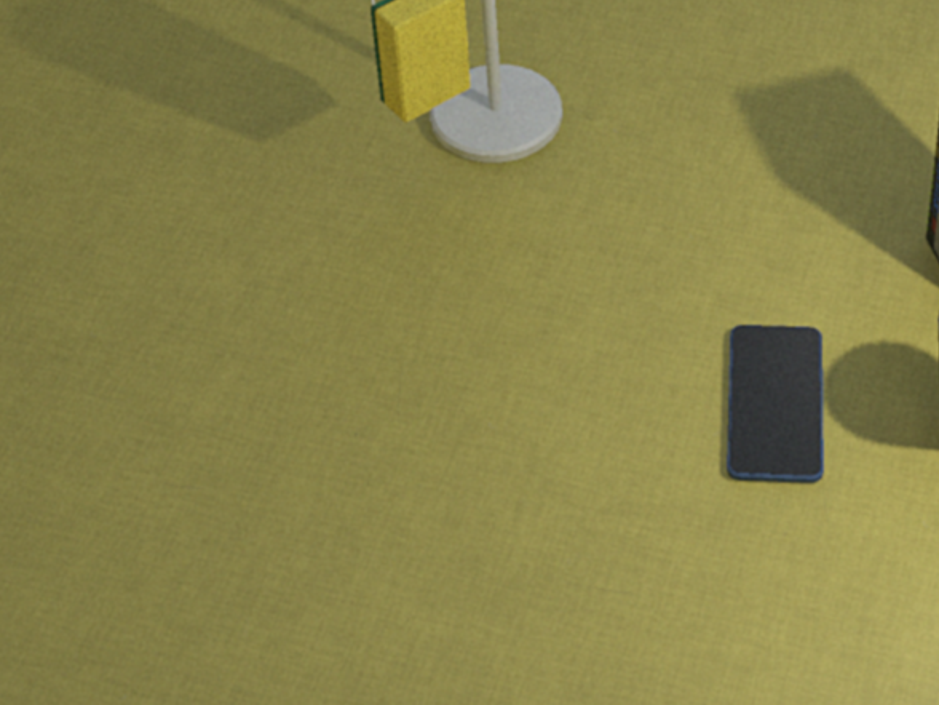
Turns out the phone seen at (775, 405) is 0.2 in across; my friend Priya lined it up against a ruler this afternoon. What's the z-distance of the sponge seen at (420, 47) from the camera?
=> 5.8ft.
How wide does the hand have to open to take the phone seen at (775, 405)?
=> About 0.2ft, going by the photo. Is 0.2 in a typo?
